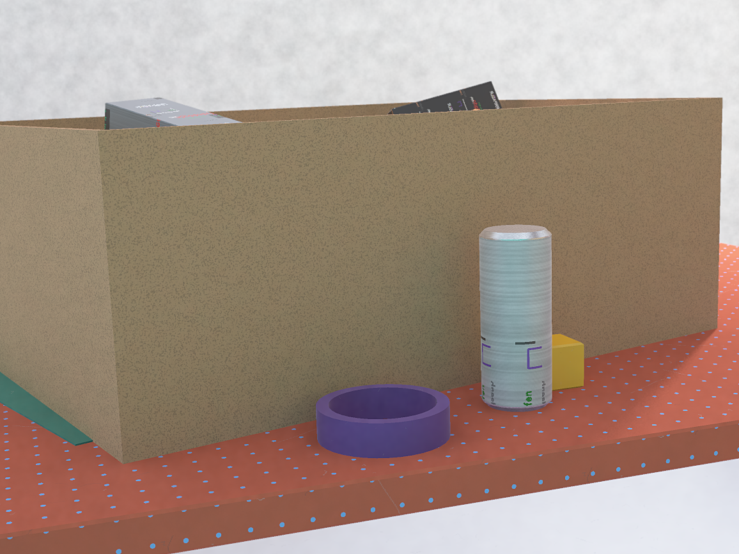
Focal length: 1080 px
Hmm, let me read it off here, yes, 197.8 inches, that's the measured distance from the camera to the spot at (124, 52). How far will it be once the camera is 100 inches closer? 97.8 inches
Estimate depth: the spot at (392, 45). 191.4 inches
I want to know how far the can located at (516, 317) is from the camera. 42.8 inches
